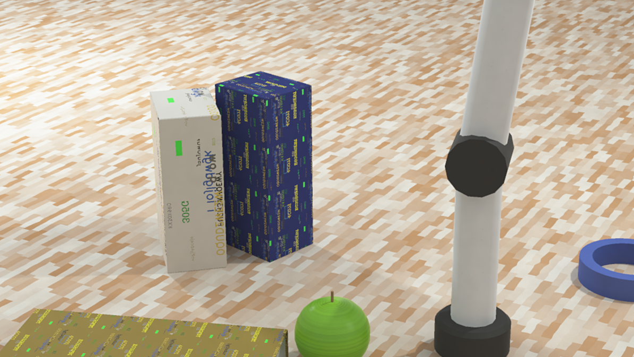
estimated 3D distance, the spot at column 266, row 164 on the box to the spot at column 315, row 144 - 39.3 centimetres
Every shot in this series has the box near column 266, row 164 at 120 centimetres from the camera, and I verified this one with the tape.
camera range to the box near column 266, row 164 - 120 centimetres
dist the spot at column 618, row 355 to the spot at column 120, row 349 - 43.4 centimetres
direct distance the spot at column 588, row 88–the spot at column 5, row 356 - 107.6 centimetres
